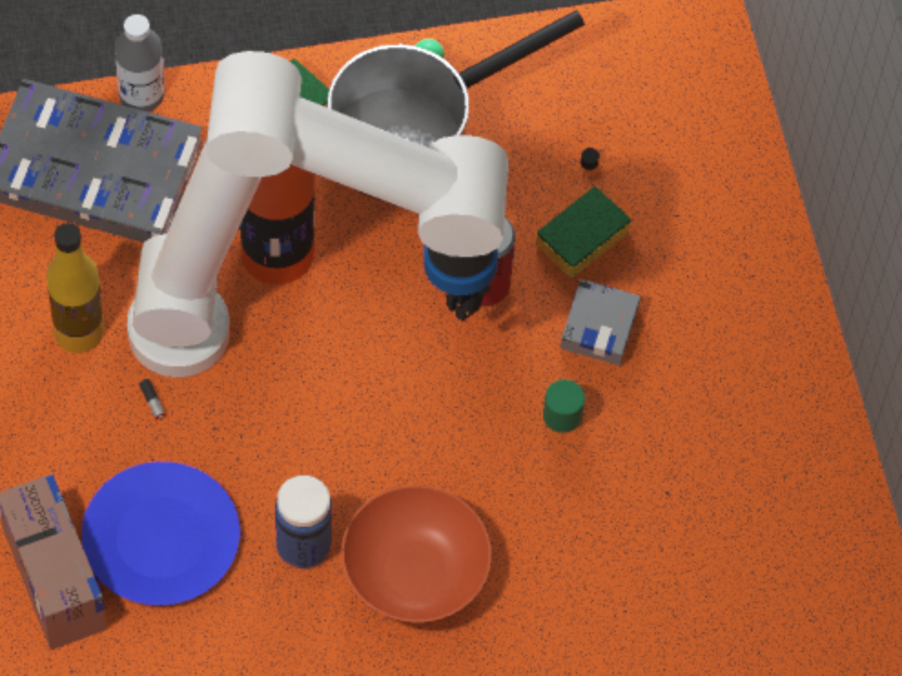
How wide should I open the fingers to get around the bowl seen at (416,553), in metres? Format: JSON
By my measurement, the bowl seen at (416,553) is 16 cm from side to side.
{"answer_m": 0.16}

